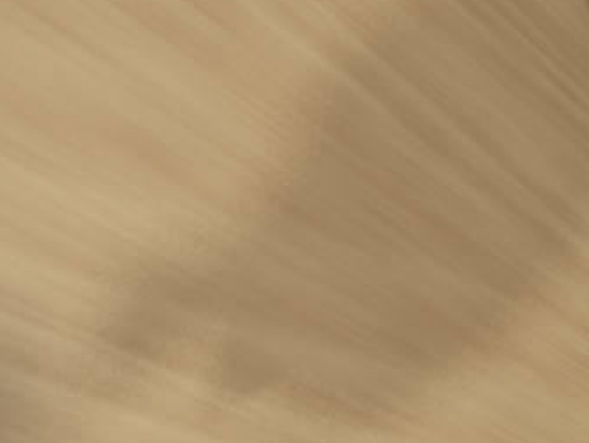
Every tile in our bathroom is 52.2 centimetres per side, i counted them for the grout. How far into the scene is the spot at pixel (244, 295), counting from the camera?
About 15.3 centimetres.
